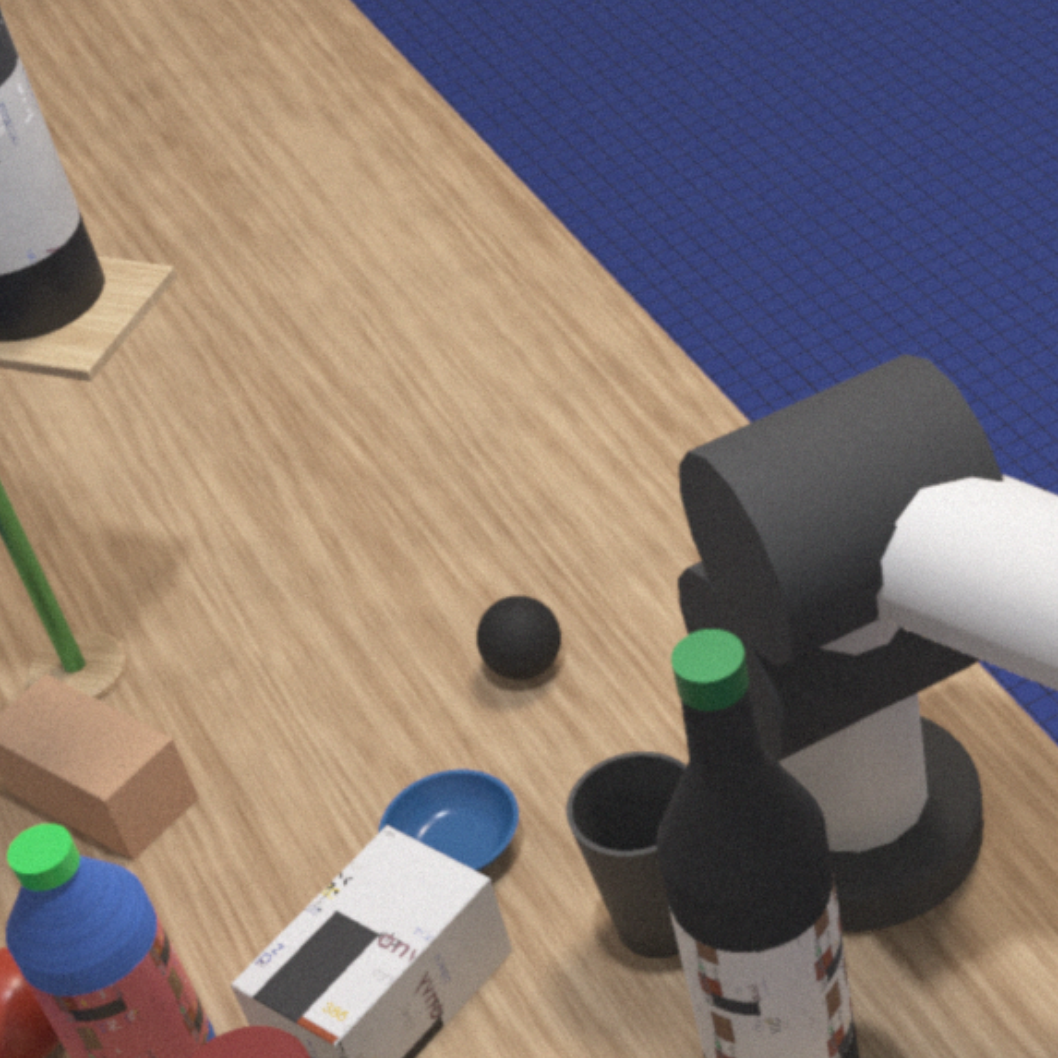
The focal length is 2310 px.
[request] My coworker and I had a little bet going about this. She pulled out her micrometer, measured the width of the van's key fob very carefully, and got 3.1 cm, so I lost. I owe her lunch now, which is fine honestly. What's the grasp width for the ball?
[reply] Something like 4.8 cm.
